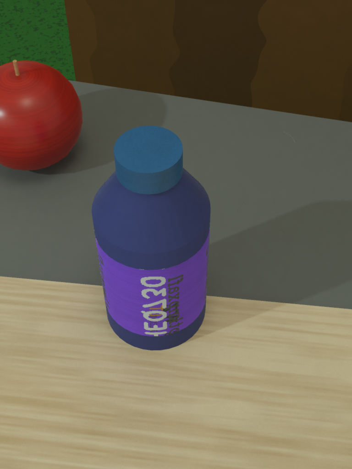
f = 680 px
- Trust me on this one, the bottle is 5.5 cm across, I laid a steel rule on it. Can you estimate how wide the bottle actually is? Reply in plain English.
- For the bottle, the width is 5.5 cm.
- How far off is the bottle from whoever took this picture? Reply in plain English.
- The distance between the lens and the bottle is 30.8 cm.
